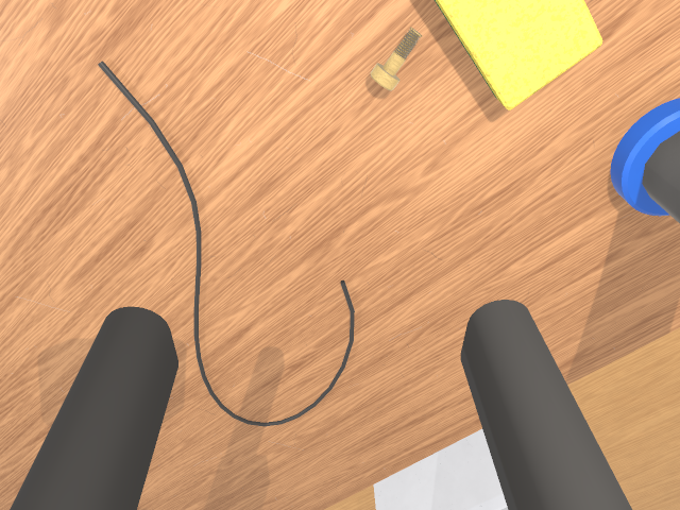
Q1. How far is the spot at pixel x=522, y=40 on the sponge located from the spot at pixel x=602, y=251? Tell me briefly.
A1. Approximately 0.217 meters.

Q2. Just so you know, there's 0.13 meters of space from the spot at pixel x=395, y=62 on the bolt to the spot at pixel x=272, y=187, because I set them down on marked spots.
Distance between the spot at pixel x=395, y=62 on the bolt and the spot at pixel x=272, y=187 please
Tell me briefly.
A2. Using the given value, 0.13 meters.

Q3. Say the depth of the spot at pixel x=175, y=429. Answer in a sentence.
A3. The depth is 0.547 meters.

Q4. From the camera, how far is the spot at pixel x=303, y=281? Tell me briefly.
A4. 0.432 meters.

